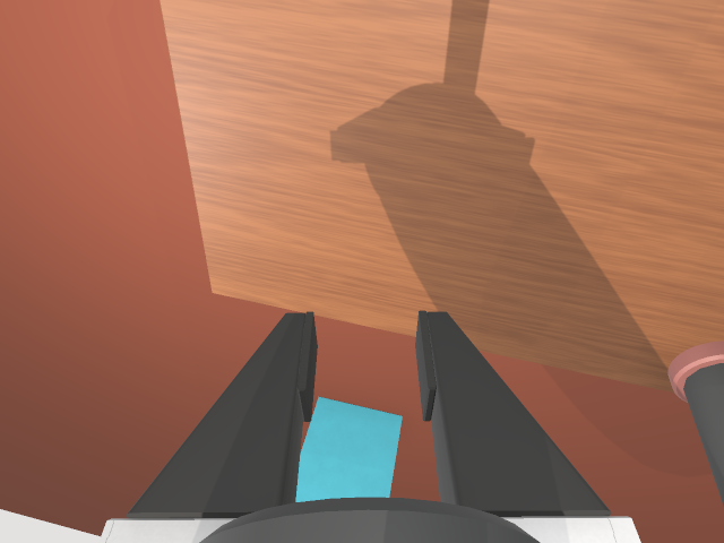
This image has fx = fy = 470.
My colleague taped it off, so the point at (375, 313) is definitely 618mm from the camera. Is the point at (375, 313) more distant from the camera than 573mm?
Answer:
Yes.
